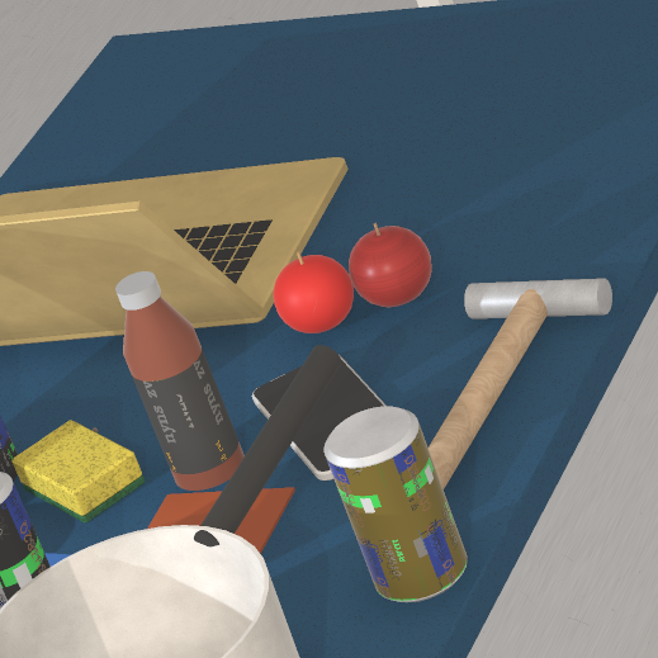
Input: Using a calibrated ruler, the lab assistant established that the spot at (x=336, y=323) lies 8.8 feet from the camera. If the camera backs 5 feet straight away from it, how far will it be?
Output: That would be 13.8 feet.
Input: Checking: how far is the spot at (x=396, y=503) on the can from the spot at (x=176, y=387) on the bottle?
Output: 0.9 feet
